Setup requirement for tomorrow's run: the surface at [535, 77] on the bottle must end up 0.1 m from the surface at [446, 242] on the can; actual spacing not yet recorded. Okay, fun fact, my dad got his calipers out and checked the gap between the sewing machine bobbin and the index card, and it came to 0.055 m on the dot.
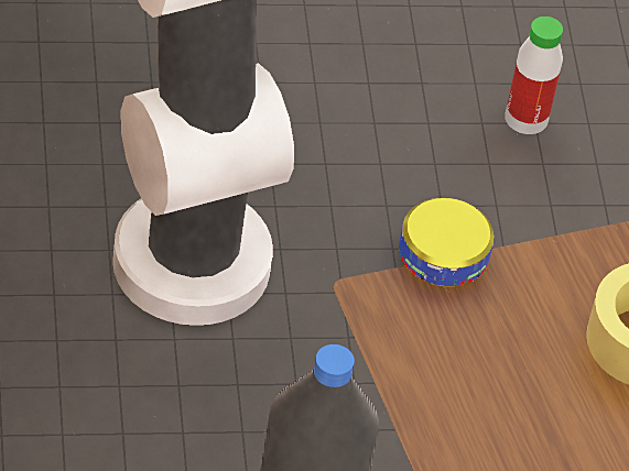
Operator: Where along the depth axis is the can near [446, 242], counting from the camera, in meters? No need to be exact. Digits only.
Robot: 3
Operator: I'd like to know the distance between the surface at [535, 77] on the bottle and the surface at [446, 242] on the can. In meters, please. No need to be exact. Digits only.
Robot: 0.2
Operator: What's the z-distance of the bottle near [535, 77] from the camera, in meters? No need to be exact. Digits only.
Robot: 3.1
